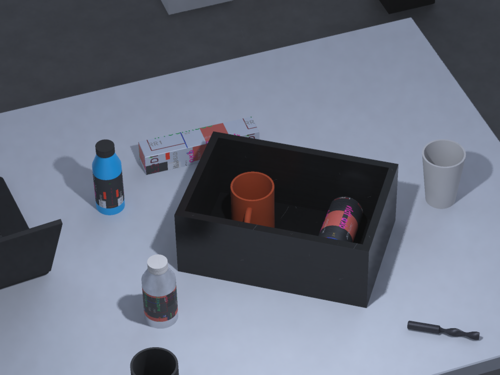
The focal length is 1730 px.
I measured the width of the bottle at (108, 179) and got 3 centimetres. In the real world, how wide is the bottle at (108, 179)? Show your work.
Physical span ~ 3.0 cm, as given
There's nothing to calculate: the width is 3.0 cm.
